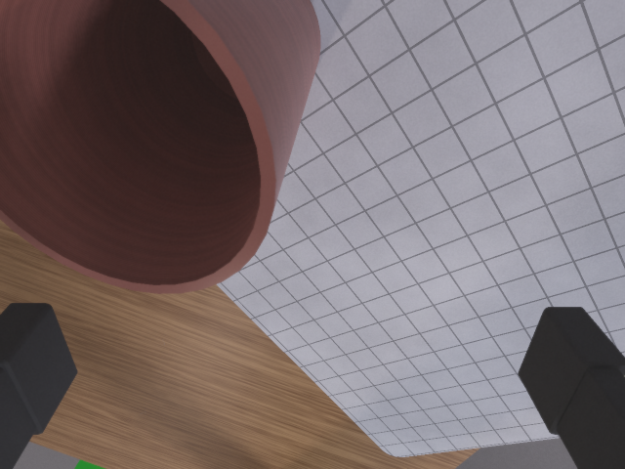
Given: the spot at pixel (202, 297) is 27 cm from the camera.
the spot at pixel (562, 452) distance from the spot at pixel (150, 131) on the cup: 168 cm
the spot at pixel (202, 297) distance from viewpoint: 27 cm
